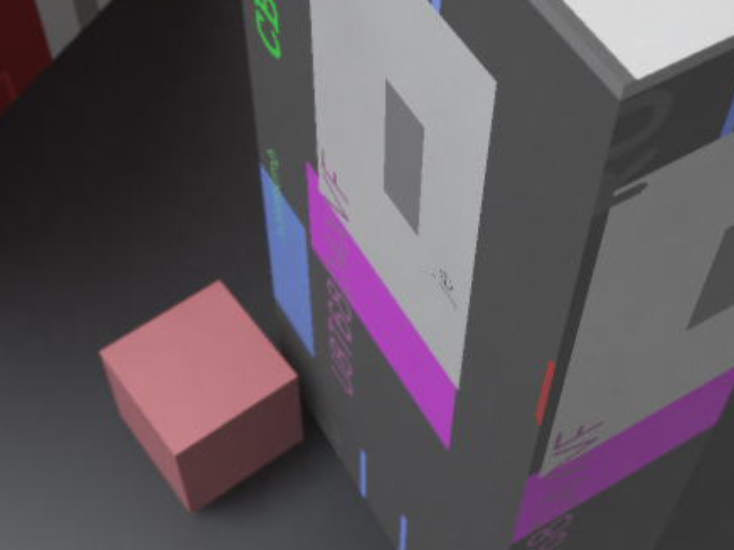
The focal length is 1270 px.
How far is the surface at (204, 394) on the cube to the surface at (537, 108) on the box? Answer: ~15.2 centimetres.
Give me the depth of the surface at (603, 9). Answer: ~11.5 centimetres.
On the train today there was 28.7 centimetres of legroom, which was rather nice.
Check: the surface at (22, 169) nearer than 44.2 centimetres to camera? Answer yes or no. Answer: Yes.
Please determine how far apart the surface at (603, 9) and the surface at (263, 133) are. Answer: ~11.6 centimetres.
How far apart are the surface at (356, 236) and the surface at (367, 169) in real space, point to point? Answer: ~2.2 centimetres.
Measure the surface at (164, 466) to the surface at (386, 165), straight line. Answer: ~12.6 centimetres.
